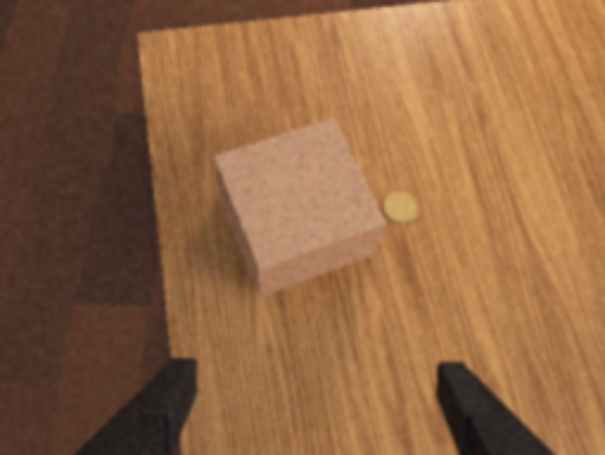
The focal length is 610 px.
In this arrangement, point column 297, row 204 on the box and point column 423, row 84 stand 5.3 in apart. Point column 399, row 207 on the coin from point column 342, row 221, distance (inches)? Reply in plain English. In the real scene, point column 399, row 207 on the coin and point column 342, row 221 are separated by 2.4 in, point to point.
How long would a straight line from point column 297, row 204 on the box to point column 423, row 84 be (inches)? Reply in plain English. A straight line from point column 297, row 204 on the box to point column 423, row 84 would be 5.3 in long.
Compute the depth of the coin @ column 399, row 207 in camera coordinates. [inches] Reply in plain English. The z-distance from the camera to the coin @ column 399, row 207 is 12.9 in.
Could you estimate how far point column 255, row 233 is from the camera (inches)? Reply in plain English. Relative to the camera, point column 255, row 233 sits at a depth of 10.8 in.
